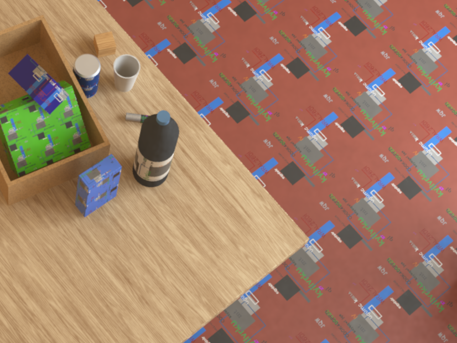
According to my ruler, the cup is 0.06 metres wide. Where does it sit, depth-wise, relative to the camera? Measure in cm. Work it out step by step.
Physical span ≈ 6.0 cm (as stated)
Edges: (114, 73), (138, 73)
Span in pixels = 138 − 114 = 24 px
Focal length ≈ 1300 px
Depth = focal length × physical span ÷ span in pixels = 1300 × 6.0 ÷ 24 = 325.0 cm
